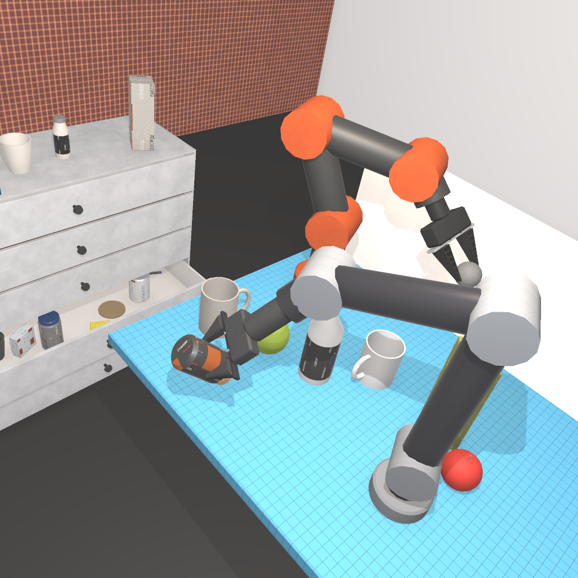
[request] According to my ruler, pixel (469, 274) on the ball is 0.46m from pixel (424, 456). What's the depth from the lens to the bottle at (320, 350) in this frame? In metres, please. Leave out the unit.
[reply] 1.011
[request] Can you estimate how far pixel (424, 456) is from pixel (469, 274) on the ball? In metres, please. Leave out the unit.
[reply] 0.46
